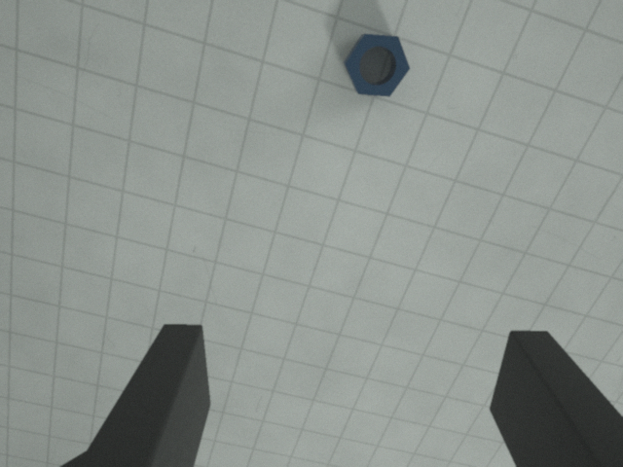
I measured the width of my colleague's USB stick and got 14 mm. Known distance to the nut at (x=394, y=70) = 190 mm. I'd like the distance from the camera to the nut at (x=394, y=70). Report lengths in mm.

190 mm

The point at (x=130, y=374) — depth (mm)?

272 mm

